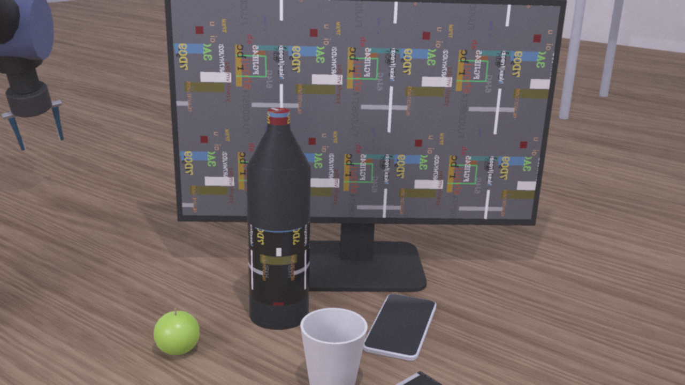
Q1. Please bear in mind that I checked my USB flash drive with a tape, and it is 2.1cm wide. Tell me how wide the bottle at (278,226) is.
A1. Around 8.6cm.

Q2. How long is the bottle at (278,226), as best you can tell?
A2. Around 31.7cm.

